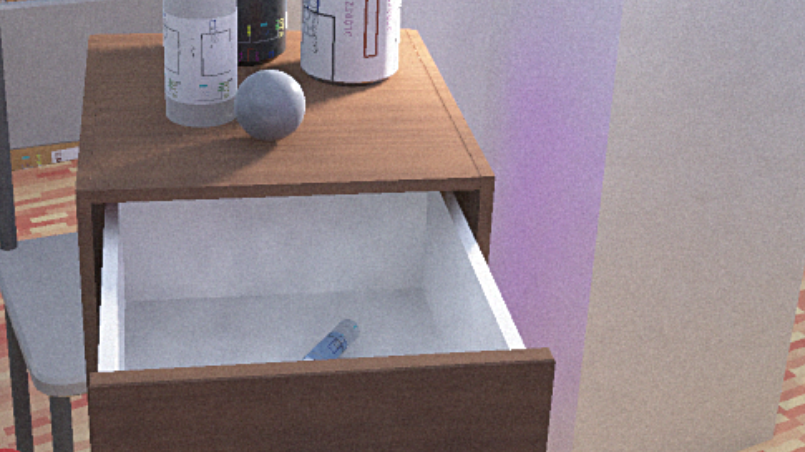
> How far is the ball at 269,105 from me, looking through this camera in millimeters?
about 819 mm
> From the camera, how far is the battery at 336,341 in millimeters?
about 839 mm
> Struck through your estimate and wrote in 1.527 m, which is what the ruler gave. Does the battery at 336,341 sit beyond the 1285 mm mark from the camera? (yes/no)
yes
